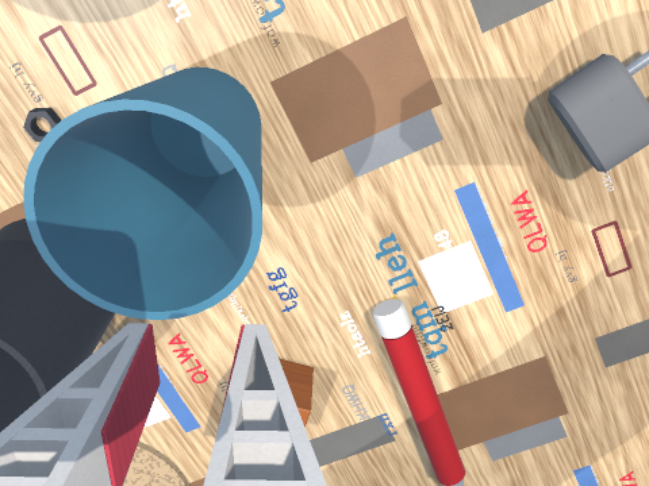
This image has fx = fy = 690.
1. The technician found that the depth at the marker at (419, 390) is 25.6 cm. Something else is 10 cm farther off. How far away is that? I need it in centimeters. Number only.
35.6
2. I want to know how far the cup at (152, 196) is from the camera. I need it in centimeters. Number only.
20.9
